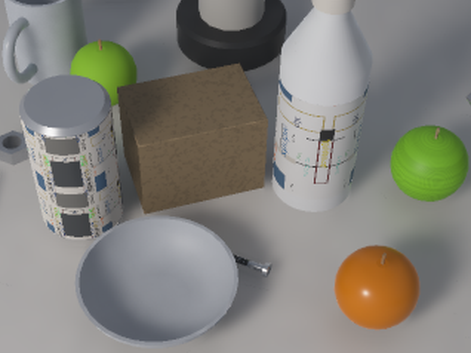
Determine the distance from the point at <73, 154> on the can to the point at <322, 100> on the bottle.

7.3 inches

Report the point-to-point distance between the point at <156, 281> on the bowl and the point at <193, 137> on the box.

4.5 inches

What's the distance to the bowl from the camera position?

27.4 inches

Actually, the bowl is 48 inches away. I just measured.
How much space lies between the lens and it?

48 inches

